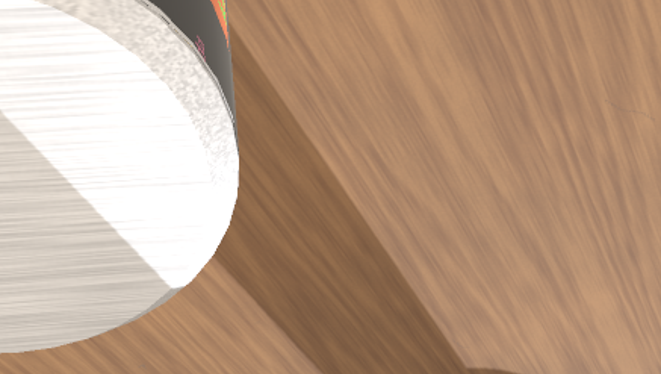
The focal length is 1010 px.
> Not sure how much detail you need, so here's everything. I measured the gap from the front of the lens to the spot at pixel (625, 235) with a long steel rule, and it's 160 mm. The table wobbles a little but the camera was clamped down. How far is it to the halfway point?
80 mm
